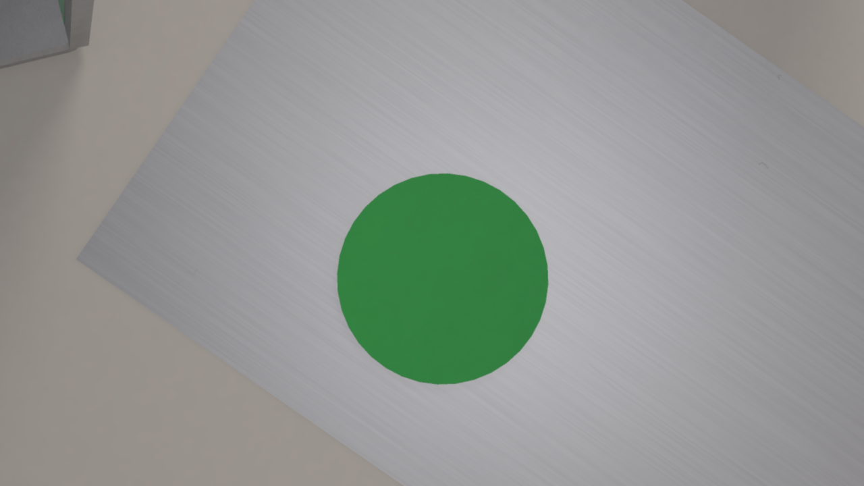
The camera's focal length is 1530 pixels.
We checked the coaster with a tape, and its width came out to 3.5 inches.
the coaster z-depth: 25.5 inches
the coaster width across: 3.5 inches
